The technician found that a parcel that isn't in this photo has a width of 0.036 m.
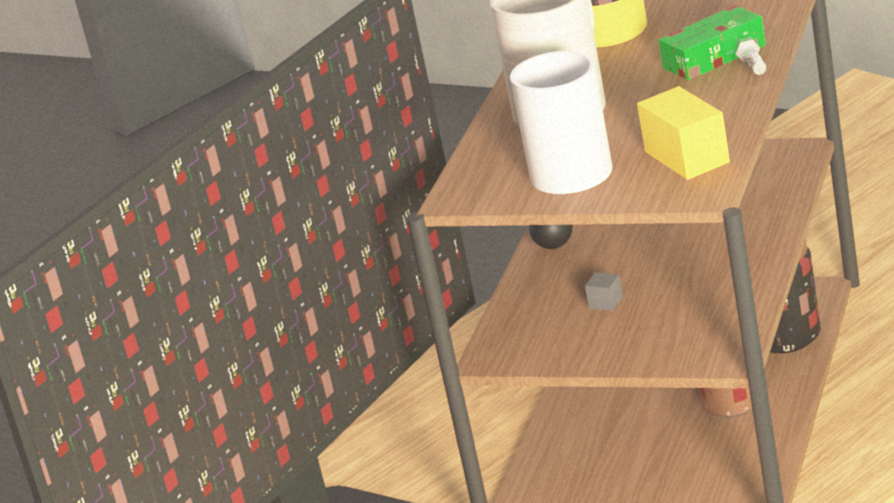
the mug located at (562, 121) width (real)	0.07 m.
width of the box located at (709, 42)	0.04 m.
